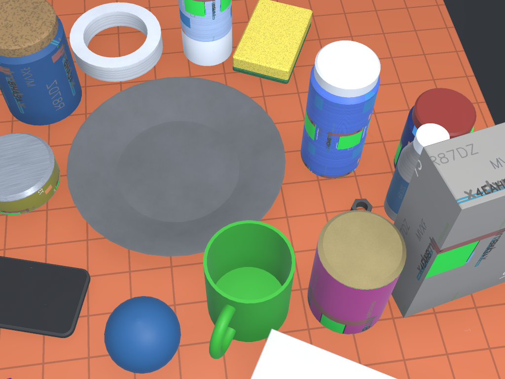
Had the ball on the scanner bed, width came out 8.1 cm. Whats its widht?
8.1 cm.
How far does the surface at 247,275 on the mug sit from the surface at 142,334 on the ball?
About 16.9 cm.
